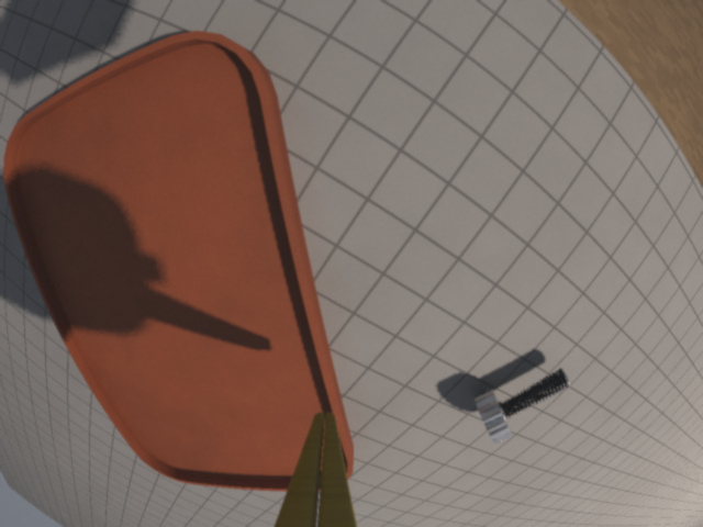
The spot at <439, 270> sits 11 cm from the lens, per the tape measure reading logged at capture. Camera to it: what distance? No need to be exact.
11 cm
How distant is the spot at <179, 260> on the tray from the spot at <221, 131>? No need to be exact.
5 cm
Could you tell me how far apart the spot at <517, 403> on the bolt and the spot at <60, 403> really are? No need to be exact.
25 cm
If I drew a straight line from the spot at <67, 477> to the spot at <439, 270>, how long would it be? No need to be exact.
35 cm
